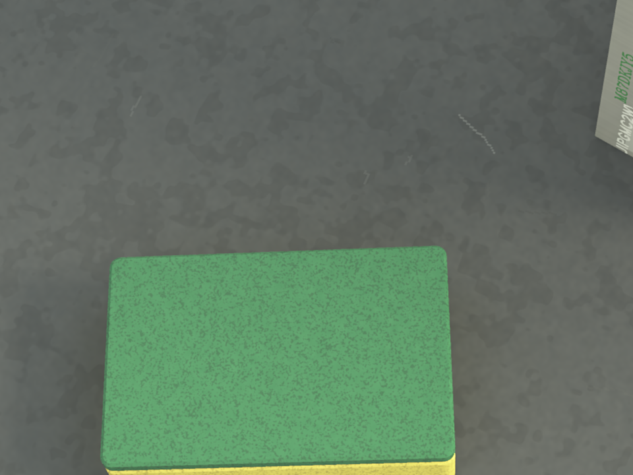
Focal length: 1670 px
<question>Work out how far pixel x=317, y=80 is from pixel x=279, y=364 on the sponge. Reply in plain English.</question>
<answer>About 4.9 inches, straight-line.</answer>
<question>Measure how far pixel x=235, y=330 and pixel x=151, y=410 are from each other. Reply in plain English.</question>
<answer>Close to 1.5 inches.</answer>
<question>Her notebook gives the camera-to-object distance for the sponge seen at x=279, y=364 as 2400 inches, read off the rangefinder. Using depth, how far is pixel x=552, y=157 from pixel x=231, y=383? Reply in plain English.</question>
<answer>Looks like 5.7 inches.</answer>
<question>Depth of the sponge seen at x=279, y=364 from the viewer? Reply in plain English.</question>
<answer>That 2400 inches doesn't fit this picture. I'd estimate 20.8 inches.</answer>
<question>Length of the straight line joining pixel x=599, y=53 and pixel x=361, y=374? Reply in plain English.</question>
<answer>roughly 6.3 inches</answer>
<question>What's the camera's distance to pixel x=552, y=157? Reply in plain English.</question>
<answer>Estimated at 23 inches.</answer>
